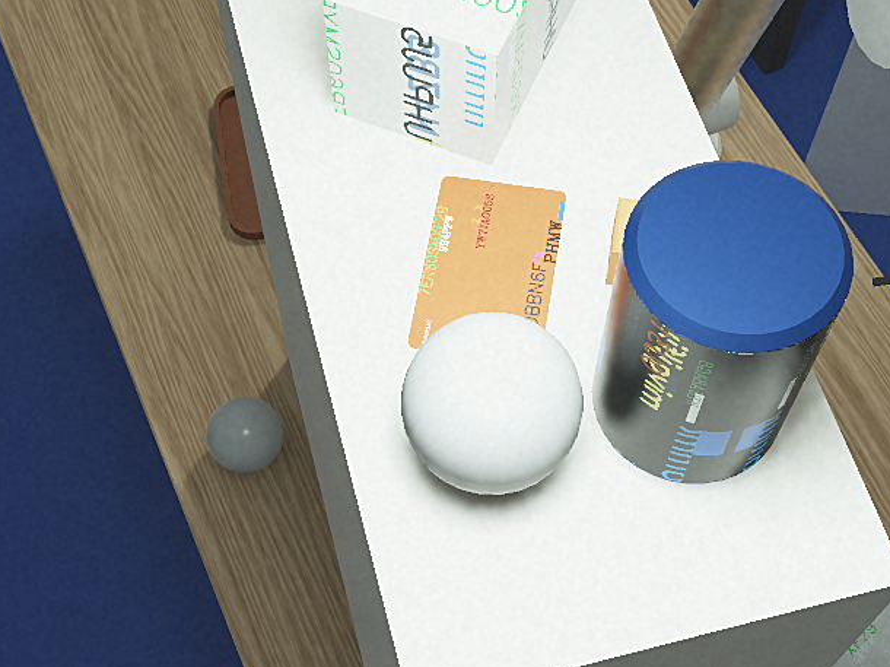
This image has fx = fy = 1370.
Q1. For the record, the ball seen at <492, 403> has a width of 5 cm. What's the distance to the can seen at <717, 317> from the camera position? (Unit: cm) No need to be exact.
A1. 33 cm

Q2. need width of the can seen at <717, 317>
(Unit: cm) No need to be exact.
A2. 6 cm

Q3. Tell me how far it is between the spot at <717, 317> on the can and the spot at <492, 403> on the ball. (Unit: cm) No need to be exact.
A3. 6 cm

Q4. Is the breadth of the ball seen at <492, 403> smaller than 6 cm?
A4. yes

